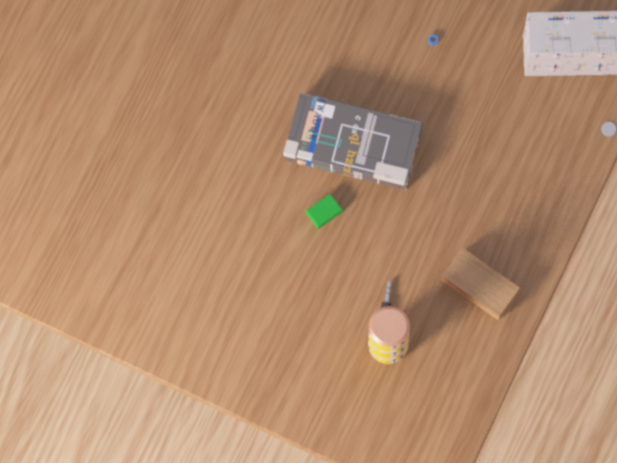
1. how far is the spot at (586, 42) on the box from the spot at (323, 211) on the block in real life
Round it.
Just about 0.4 m.
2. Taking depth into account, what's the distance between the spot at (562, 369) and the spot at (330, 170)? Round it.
Roughly 0.9 m in a straight line.
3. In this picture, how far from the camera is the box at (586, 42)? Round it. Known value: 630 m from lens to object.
630 m can't be right. It looks like about 3.4 m.
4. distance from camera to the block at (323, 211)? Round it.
3.5 m.
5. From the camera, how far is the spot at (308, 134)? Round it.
Close to 3.5 m.
